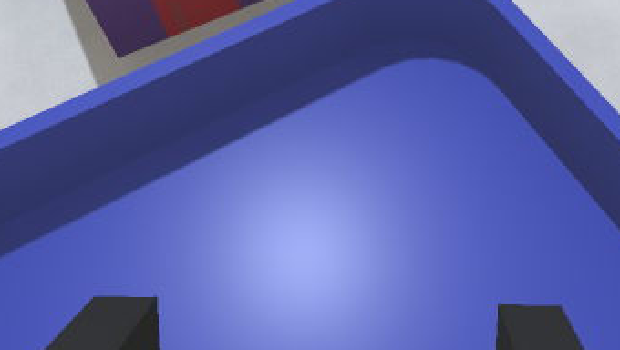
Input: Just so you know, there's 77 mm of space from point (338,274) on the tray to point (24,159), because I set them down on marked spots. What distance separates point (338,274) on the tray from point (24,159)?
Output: 77 mm.
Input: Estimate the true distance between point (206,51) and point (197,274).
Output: About 53 mm.
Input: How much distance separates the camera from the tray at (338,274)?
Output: About 159 mm.
